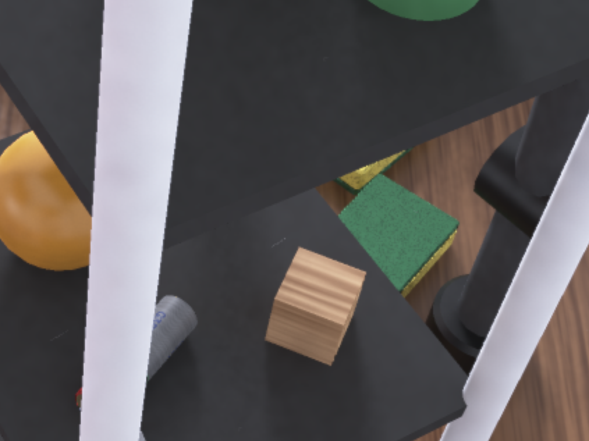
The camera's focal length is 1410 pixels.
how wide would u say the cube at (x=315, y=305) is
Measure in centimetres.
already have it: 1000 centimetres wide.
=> 1000 centimetres can't be right. It looks like about 3.6 centimetres.
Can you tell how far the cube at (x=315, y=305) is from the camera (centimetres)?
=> 66 centimetres
